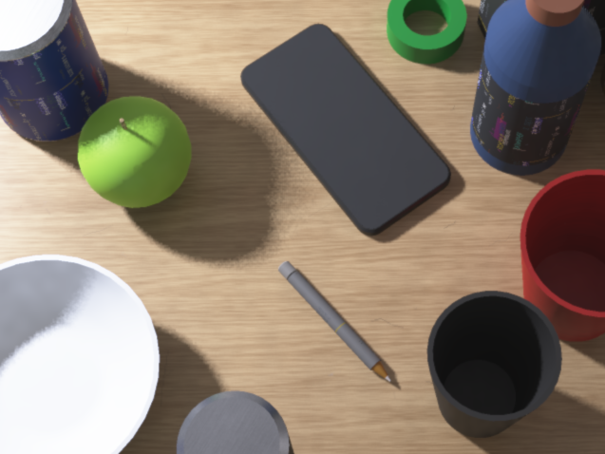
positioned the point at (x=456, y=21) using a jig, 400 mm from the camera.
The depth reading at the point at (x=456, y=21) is 400 mm.
